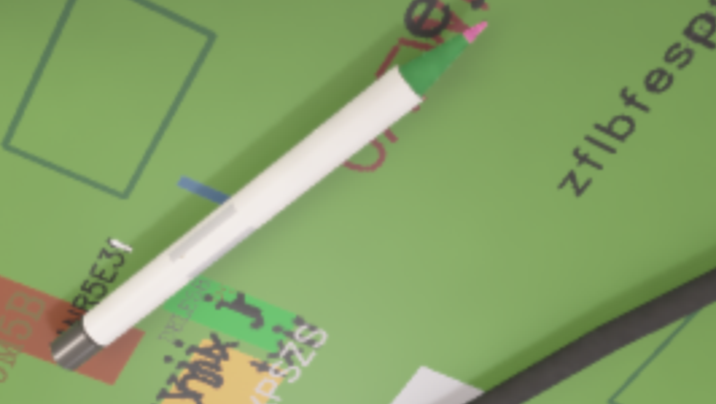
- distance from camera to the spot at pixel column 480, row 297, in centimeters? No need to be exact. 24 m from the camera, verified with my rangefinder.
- It looks closer to 24 cm, so I'd double-check that 24 m.
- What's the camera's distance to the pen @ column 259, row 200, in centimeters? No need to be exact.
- 21 cm.
